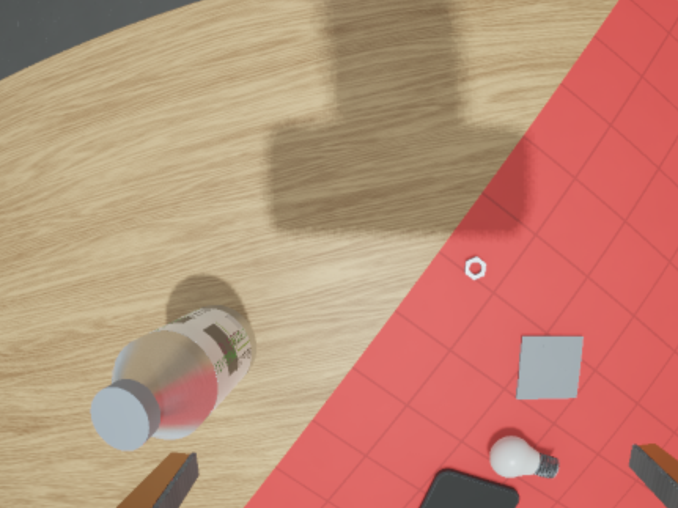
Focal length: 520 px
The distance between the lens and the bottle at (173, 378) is 23 cm.
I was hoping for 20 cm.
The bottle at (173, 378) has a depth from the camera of 23 cm.
